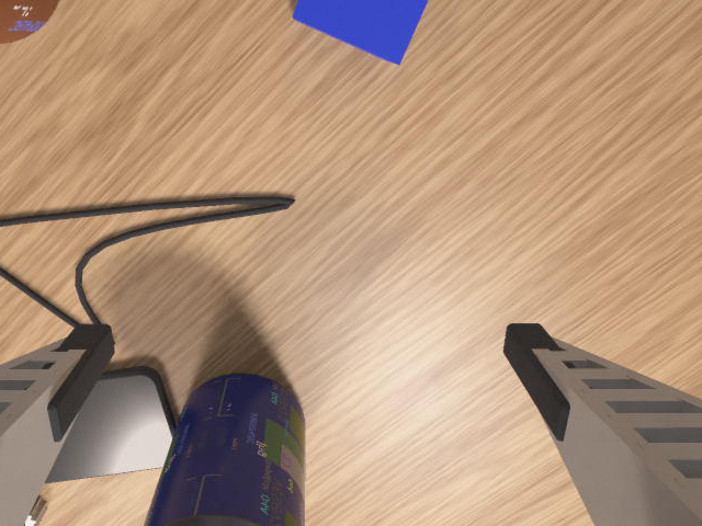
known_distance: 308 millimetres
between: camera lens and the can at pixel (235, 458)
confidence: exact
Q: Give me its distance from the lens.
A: It's 308 millimetres.
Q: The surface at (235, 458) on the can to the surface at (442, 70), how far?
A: It comes to 249 millimetres.
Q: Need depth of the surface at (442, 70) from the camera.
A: The depth is 324 millimetres.
